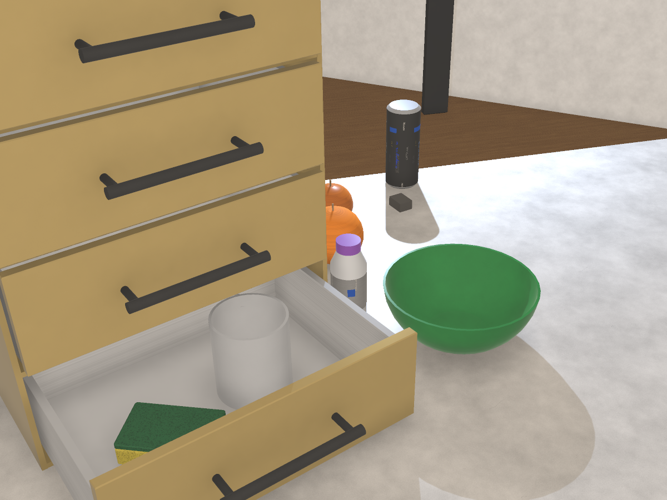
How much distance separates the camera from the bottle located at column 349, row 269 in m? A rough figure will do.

0.95 meters

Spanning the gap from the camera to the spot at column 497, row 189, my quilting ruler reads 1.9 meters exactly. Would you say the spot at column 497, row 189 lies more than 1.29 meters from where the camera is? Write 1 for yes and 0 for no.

1

